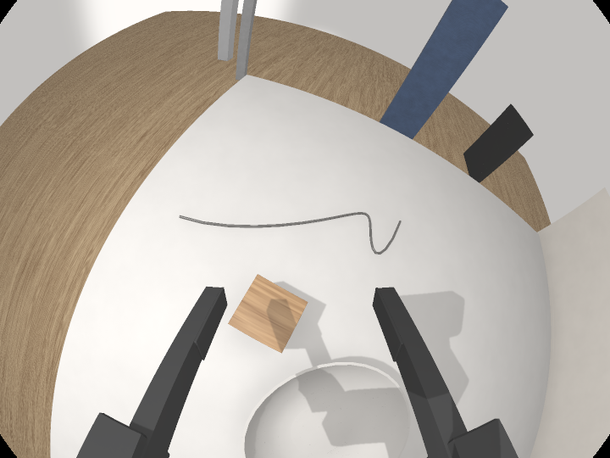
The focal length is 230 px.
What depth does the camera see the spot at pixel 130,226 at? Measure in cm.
24.3 cm
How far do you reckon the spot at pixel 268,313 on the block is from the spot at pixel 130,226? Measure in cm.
22.1 cm
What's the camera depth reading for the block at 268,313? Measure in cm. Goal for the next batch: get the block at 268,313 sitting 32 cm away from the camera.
19.5 cm
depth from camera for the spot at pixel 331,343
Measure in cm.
24.7 cm
